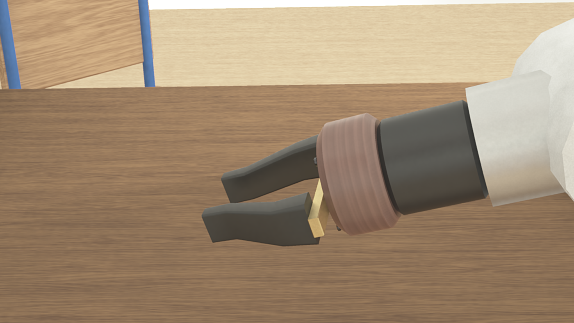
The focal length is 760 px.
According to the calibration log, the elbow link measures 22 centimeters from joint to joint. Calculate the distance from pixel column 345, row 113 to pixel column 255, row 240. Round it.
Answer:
75 centimeters
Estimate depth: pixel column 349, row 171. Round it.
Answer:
40 centimeters
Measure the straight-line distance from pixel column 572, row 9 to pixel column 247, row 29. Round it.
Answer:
221 centimeters
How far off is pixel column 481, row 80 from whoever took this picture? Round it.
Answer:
361 centimeters
